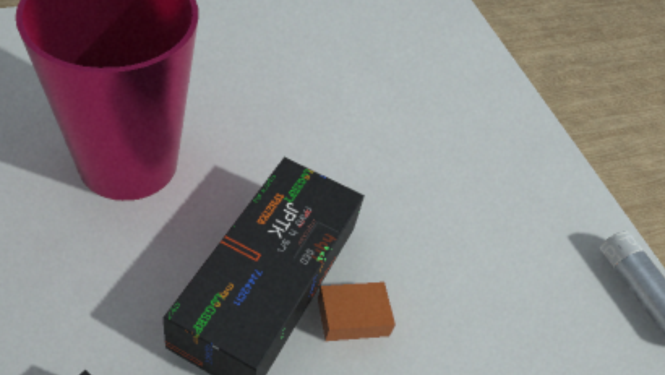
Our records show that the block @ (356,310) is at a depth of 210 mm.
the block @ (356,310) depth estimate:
210 mm
